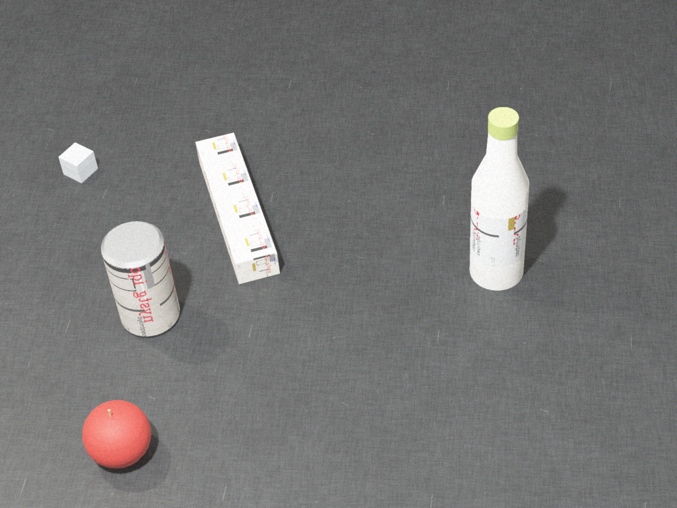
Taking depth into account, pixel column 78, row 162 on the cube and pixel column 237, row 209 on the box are 22cm apart.
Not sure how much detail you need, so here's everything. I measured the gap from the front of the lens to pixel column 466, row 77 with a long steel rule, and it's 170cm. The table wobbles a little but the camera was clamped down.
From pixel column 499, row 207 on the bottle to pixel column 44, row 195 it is 58cm.
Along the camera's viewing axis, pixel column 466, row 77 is 170cm out.
